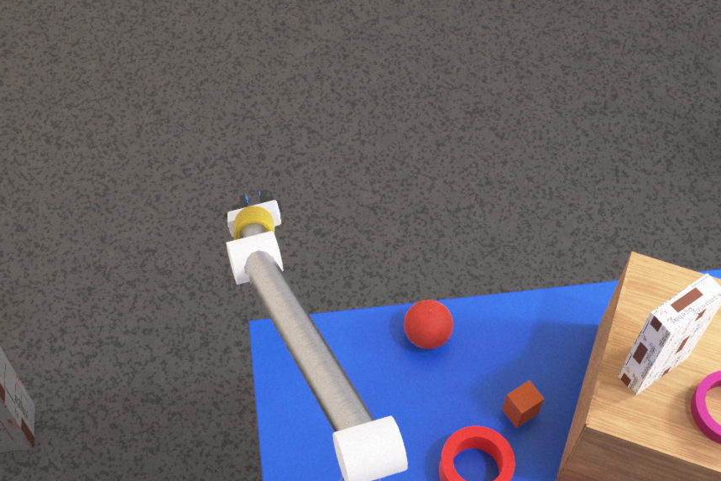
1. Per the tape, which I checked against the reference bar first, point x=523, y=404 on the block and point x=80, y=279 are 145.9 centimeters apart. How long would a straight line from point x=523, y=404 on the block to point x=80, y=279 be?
145.9 centimeters
